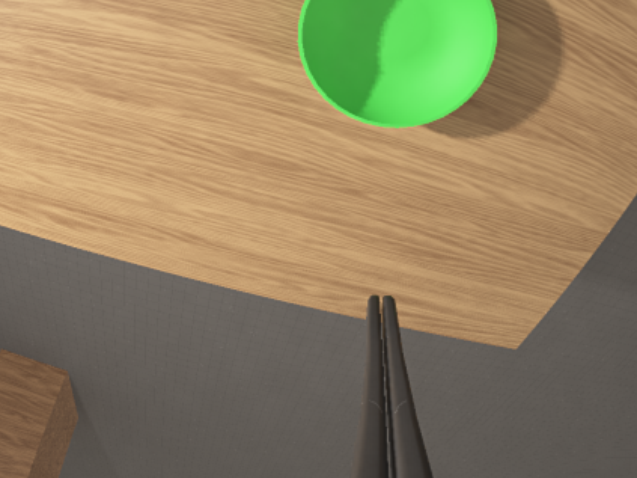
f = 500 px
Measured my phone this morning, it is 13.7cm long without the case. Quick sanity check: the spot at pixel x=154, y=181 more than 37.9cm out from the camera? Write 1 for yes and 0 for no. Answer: 1
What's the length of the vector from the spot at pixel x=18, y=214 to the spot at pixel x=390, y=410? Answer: 54.6cm
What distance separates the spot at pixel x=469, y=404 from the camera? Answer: 222.6cm
